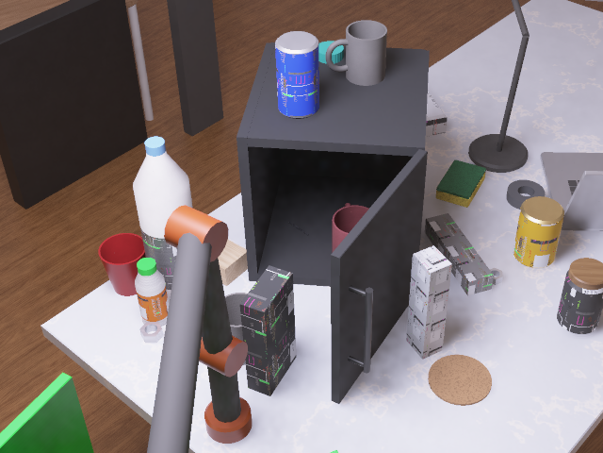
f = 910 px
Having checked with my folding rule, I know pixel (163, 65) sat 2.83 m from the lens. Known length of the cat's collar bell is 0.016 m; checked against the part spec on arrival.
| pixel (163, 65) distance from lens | 2.83 m. |
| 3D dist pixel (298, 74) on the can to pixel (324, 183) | 0.36 m. |
